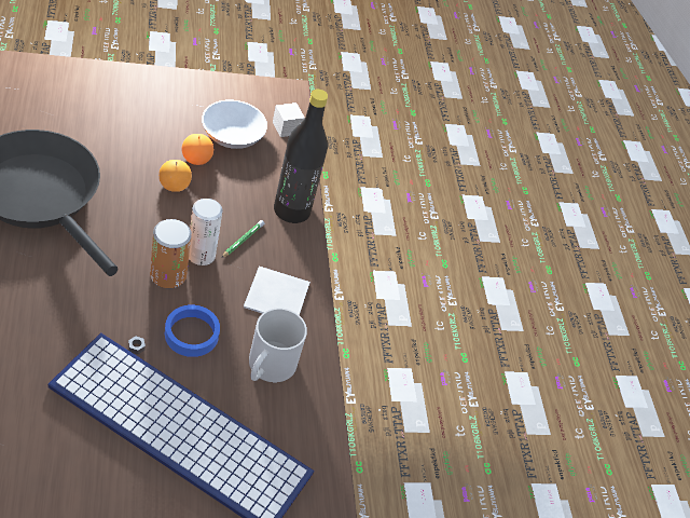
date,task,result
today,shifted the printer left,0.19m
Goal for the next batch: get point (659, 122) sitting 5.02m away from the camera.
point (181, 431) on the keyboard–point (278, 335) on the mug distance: 0.25m
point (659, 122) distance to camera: 3.81m
